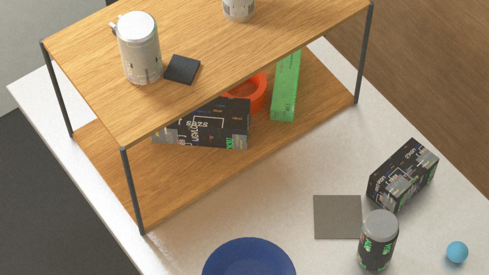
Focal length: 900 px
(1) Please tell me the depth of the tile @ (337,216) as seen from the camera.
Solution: 1.72 meters
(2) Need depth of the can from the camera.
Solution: 1.43 meters
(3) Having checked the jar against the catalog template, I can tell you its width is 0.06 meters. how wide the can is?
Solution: 0.06 meters
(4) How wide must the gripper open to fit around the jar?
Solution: 0.06 meters
